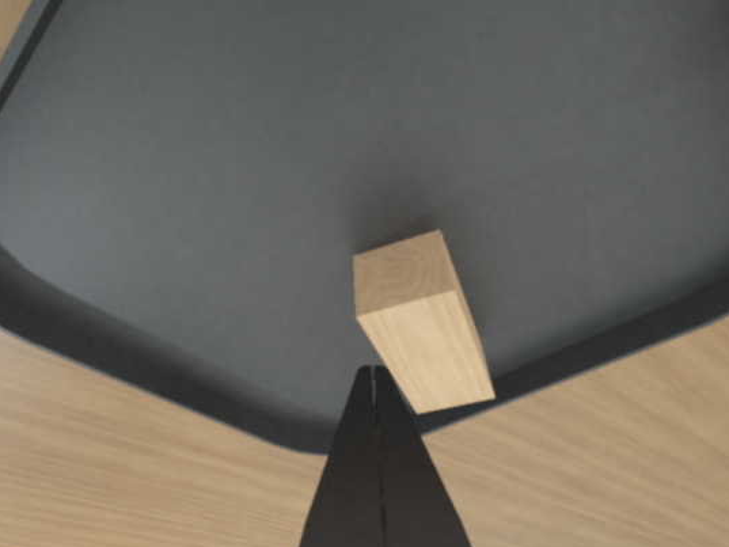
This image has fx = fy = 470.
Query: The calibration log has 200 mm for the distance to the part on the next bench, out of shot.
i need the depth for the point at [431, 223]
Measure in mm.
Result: approximately 147 mm
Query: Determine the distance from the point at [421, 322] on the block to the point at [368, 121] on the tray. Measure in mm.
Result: approximately 59 mm
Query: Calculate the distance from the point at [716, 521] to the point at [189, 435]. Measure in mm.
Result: approximately 391 mm
